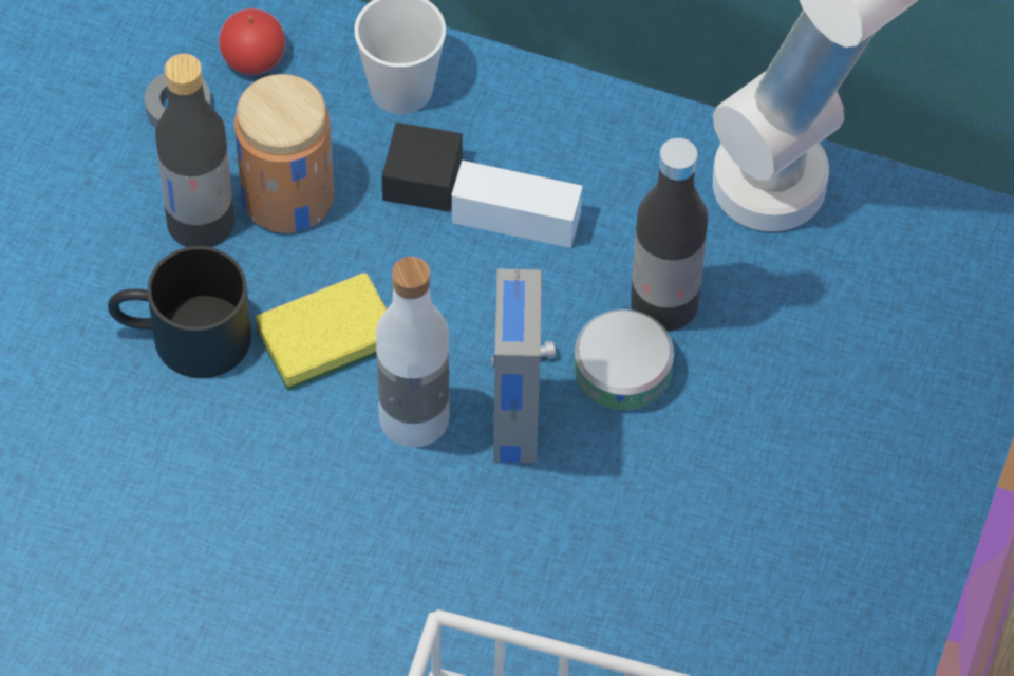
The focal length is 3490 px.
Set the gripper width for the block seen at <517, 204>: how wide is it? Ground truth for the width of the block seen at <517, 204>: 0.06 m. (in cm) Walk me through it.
Physical size ≈ 6.0 cm (from the question)
So the width is 6.0 cm.
